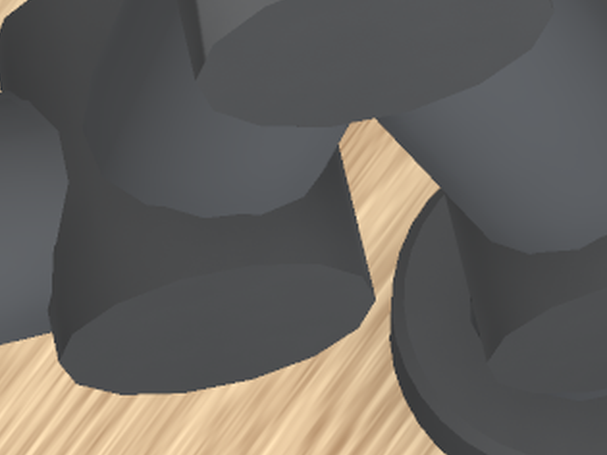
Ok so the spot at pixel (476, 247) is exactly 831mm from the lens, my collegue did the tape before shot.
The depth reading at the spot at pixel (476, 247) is 831mm.
